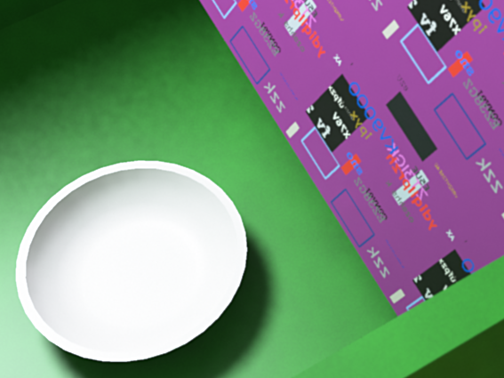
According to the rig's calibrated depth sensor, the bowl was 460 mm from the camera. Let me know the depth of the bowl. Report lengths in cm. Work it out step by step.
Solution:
Depth ≈ 46.0 cm (as stated)
Answer: 46.0 cm
